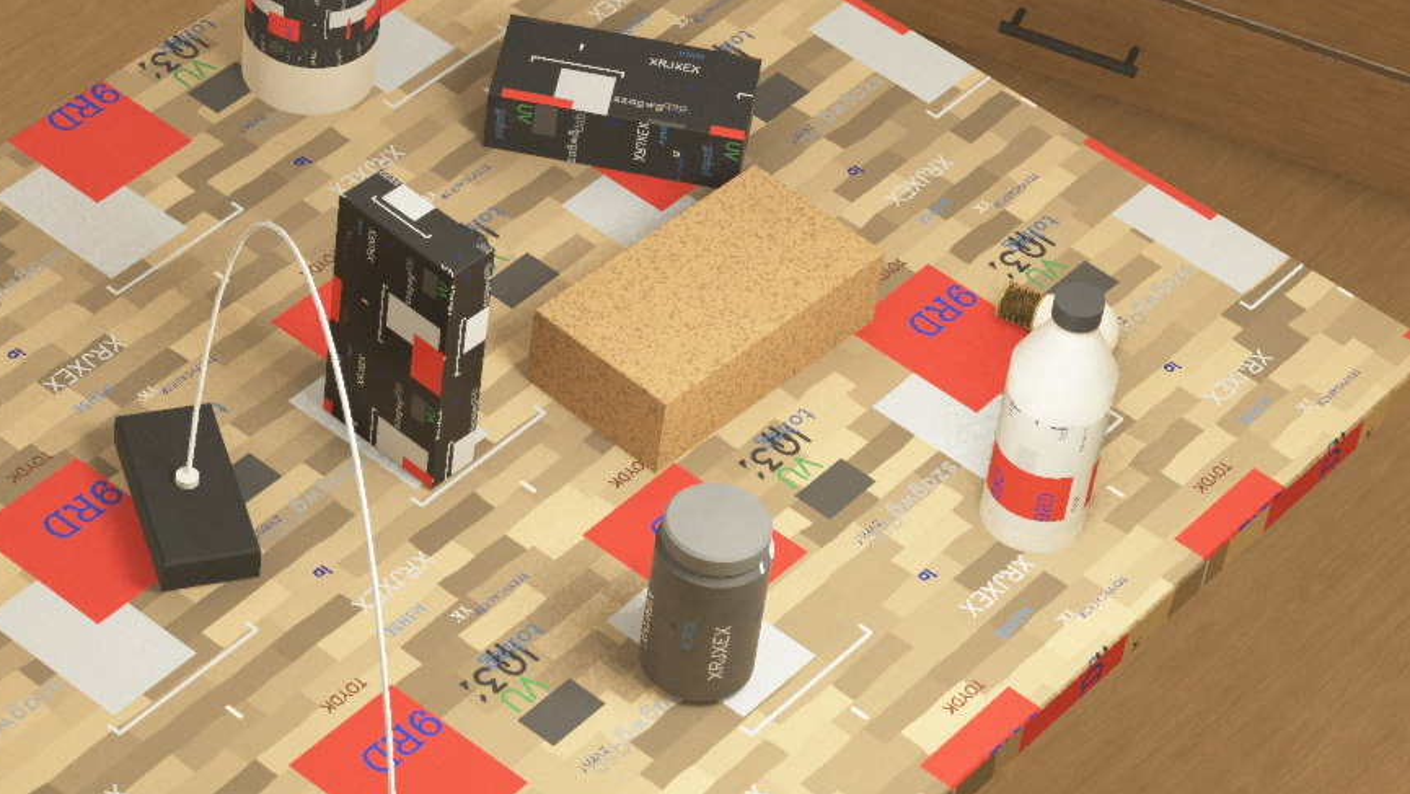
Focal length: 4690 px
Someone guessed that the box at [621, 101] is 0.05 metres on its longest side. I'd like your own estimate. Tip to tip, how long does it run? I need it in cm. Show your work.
Distance ≈ 302.1 cm
Edges: (492, 79), (750, 125)
Apparent size = sqrt((750 - 492)^2 + (125 - 79)^2) = 262 px
True size = distance * apparent size / focal length = 302.1 * 262 / 4690 = 16.9 cm
